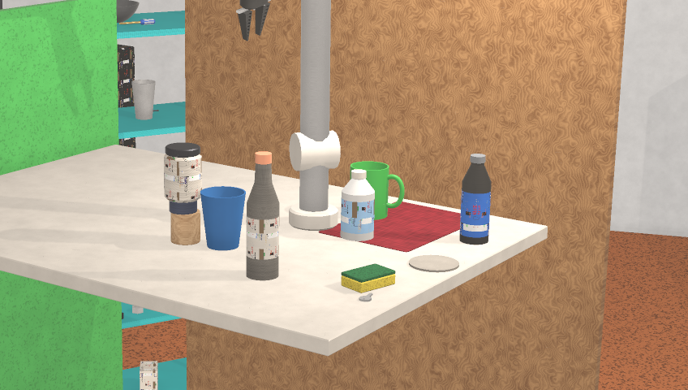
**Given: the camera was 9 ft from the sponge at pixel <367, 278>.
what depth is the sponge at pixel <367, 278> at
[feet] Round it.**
9 ft.

